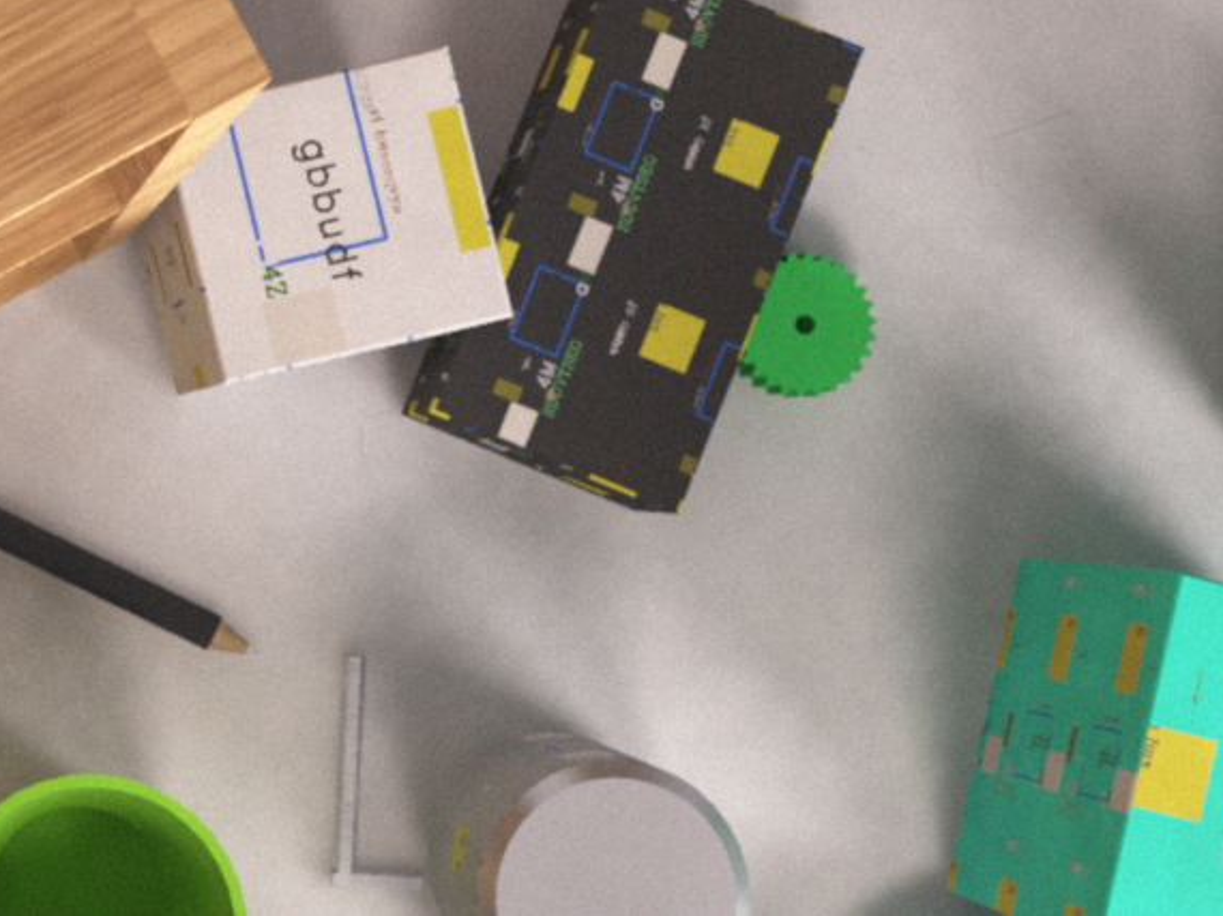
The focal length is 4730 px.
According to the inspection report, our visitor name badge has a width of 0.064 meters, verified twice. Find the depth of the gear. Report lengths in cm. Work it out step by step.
Real size: about 3.1 cm
Opposite edges: (760, 310), (870, 354)
Apparent size = sqrt((870 - 760)^2 + (354 - 310)^2) = 118 px
Distance from the camera = focal length * real size / apparent size = 4730 * 3.1 / 118 = 124.3 cm
